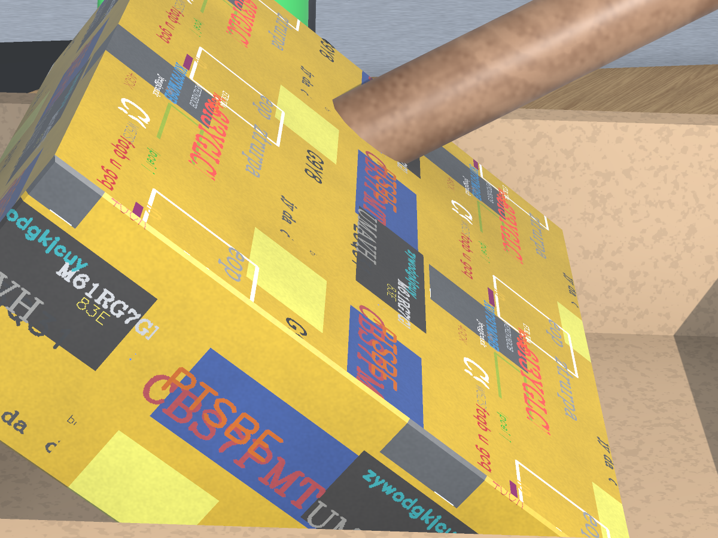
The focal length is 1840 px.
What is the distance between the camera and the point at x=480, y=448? The point at x=480, y=448 sits about 37.8 centimetres away.
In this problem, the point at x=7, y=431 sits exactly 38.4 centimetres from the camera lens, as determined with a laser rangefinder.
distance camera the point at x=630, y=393 Depth: 58.3 centimetres.
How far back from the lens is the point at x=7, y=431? 38.4 centimetres.
